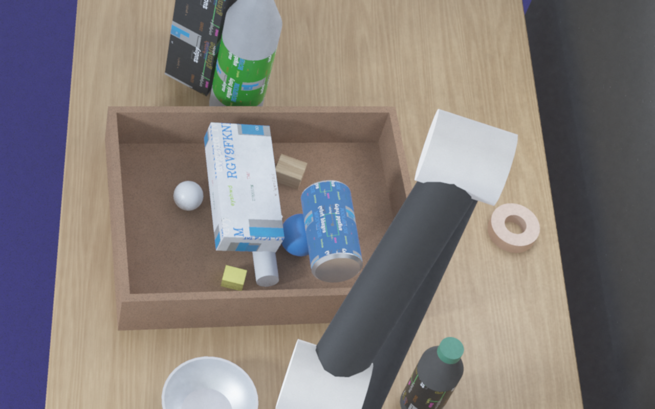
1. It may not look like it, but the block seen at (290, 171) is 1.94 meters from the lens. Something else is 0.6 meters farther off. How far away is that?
2.54 meters.
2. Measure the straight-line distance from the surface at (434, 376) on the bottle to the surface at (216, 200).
0.37 meters.
